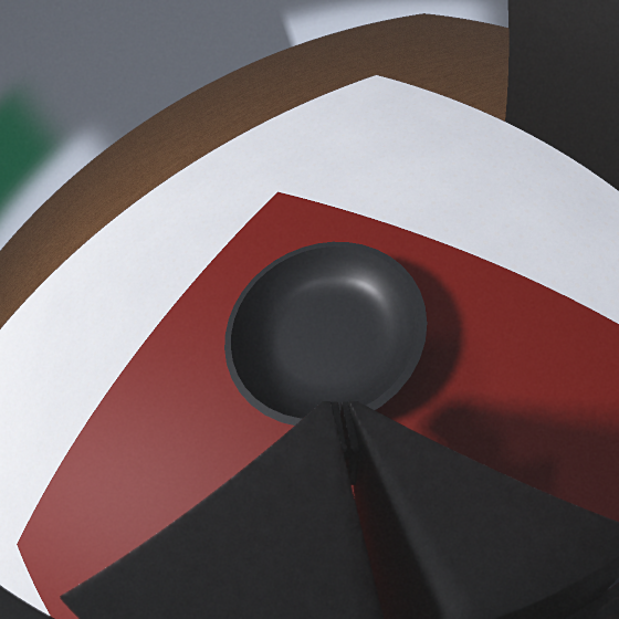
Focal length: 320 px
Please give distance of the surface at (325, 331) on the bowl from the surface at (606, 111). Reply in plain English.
Around 52.7 cm.
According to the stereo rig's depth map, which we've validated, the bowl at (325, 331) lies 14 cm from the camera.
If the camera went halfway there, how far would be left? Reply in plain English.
Going by the figure you gave, it's 7 cm.
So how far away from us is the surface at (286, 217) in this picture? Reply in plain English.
Depth: 19.3 cm.
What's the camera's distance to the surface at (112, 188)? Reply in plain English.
The depth is 227.5 cm.
